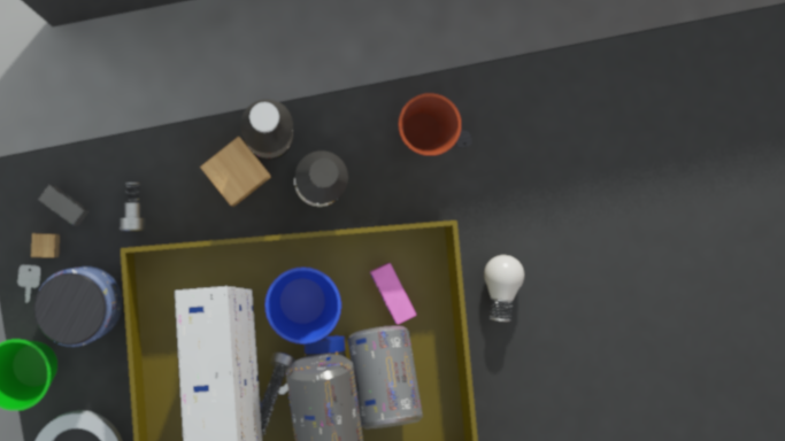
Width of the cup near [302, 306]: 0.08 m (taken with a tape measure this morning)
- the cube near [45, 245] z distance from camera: 1.2 m
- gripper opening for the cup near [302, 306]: 0.08 m
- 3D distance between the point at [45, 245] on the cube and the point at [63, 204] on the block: 0.05 m
